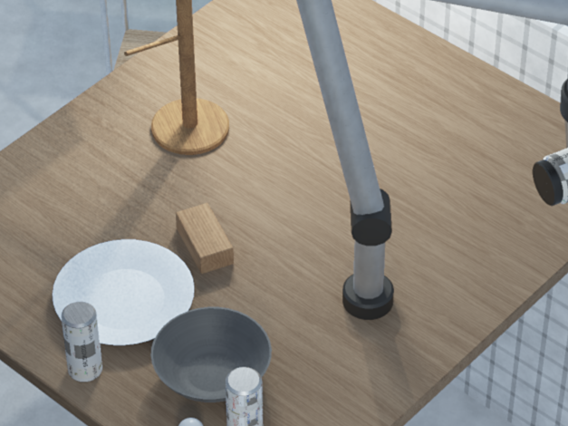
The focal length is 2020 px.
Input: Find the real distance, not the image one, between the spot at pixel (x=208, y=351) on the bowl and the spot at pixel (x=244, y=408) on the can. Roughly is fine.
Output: Roughly 0.2 meters in a straight line.
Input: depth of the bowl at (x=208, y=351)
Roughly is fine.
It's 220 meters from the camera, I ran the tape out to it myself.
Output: It looks closer to 3.1 meters, so I'd double-check that 220 meters.
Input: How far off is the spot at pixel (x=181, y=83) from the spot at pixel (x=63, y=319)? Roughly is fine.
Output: I get 0.6 meters.
